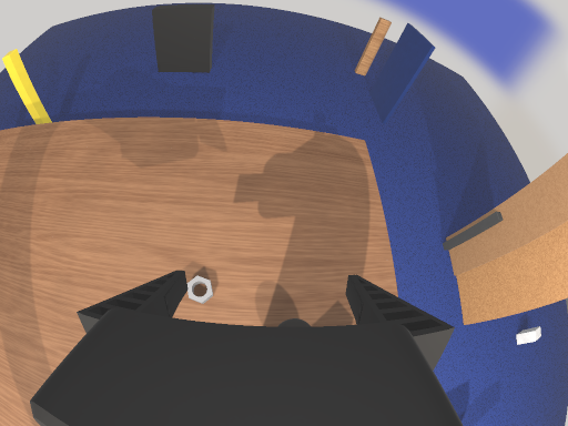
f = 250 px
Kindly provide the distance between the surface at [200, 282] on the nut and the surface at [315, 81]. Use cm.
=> 233.1 centimetres
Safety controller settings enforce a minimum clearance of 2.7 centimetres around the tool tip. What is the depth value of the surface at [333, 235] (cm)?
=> 31.3 centimetres
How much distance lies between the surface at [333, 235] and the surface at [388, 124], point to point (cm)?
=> 213.3 centimetres
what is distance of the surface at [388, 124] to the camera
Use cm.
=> 204.2 centimetres
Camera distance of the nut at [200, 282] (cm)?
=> 24.5 centimetres
